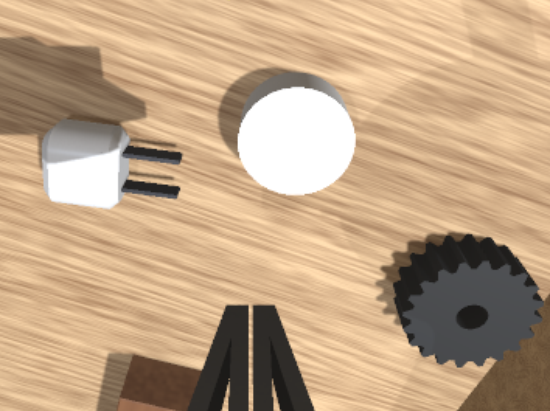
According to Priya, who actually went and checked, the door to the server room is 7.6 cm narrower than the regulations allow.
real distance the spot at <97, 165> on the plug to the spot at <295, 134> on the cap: 6.2 cm.
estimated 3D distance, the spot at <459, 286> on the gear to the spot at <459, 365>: 3.6 cm.
